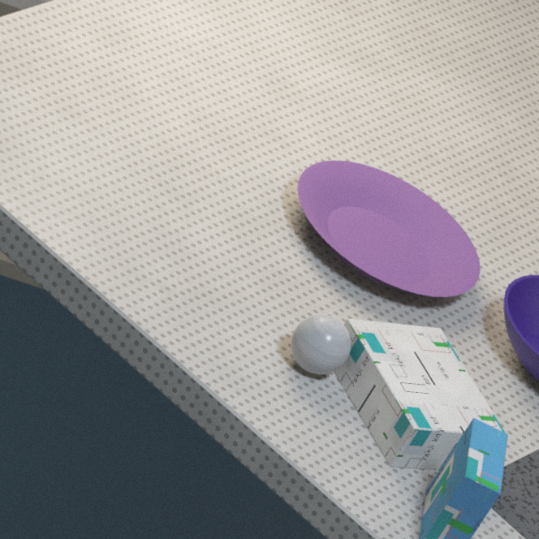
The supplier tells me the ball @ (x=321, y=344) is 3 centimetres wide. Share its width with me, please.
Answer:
3 centimetres
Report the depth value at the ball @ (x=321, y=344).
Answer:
approximately 222 centimetres
